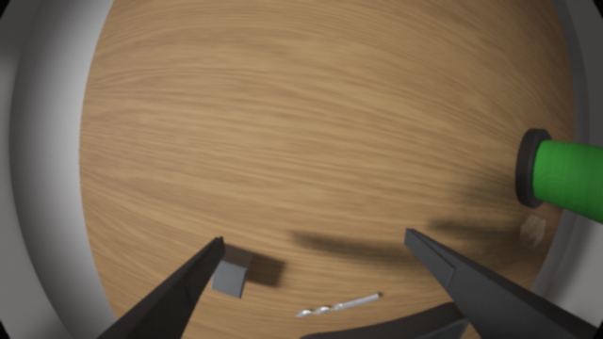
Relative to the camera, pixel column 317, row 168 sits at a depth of 5 in.
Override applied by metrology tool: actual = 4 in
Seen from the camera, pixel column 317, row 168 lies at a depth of 4 in.
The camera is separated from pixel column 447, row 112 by 4 in.
